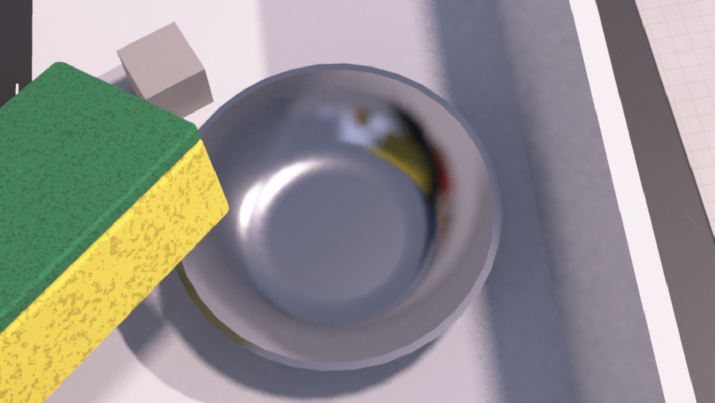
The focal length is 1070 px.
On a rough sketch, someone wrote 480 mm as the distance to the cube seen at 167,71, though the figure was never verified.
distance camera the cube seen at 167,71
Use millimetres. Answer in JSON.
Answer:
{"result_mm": 455}
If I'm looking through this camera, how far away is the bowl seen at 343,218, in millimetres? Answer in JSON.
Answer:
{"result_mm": 452}
